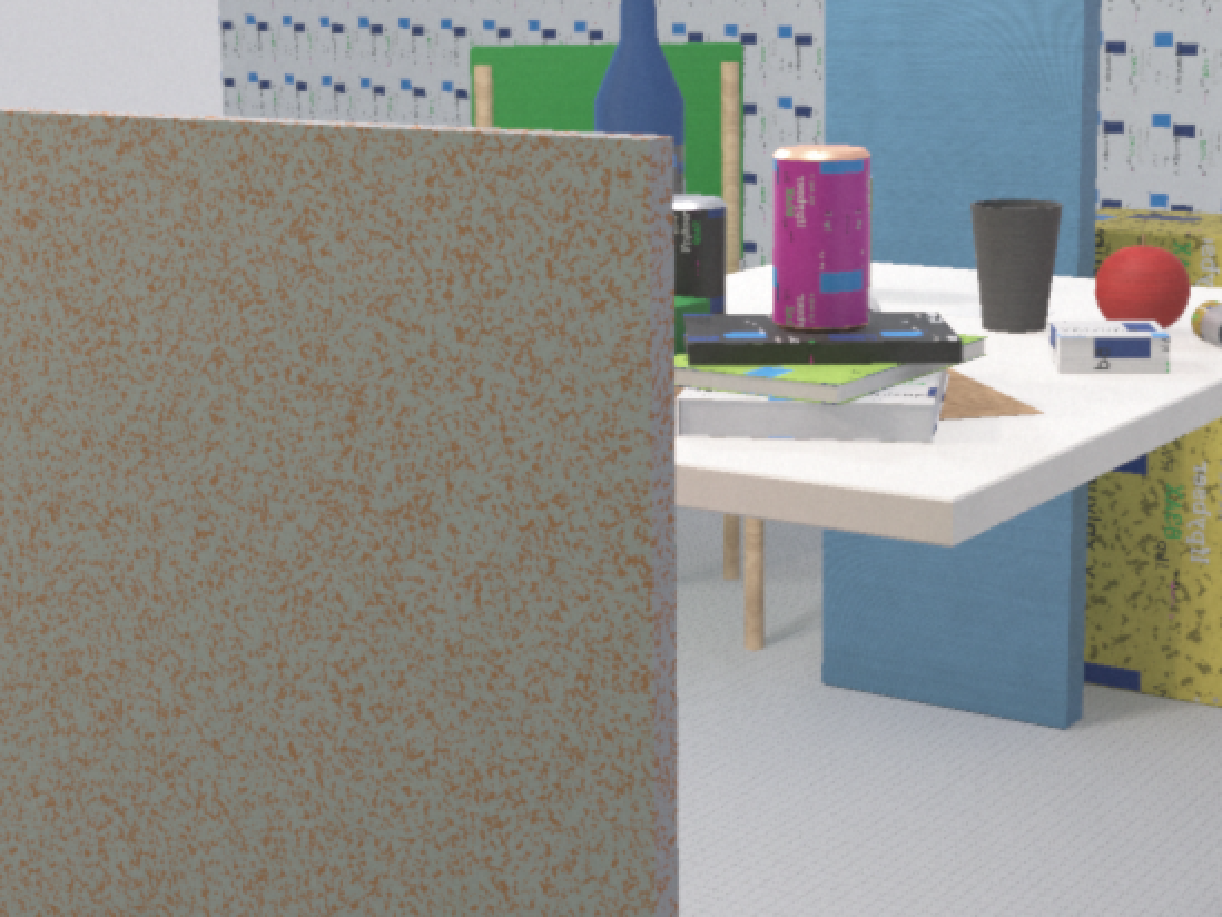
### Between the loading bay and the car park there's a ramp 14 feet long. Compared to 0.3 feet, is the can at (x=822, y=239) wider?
No

